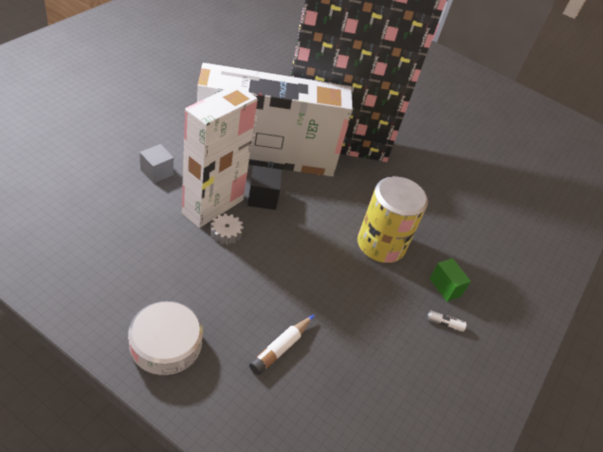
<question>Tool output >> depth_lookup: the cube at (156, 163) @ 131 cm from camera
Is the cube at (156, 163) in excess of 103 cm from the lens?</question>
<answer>yes</answer>
